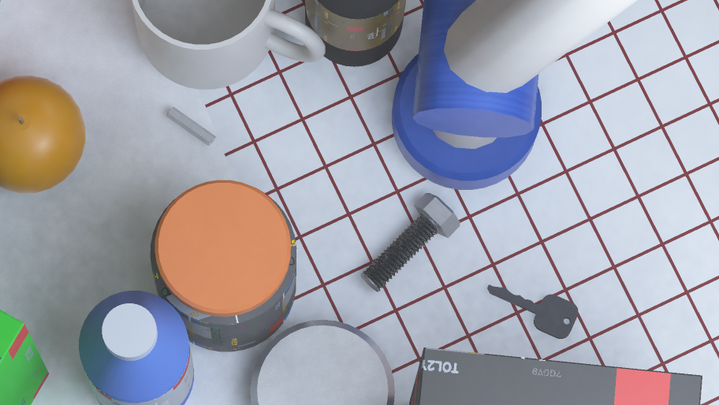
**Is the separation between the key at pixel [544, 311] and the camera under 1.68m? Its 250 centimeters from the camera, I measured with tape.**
No.

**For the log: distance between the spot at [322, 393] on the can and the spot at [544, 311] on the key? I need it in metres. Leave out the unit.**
0.19

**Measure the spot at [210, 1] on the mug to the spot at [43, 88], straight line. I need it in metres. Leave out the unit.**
0.16

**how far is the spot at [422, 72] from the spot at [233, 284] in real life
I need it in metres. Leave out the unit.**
0.2

